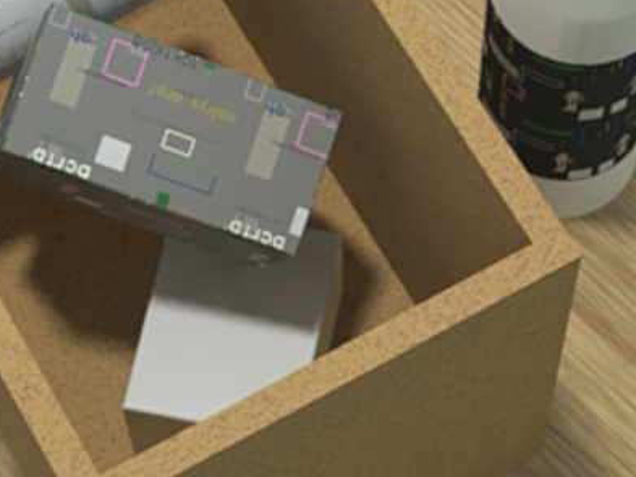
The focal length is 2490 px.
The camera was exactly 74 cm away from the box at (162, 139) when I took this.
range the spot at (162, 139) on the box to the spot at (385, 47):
7.3 cm.
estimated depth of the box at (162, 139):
74 cm.
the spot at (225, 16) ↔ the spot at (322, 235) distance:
12.2 cm.
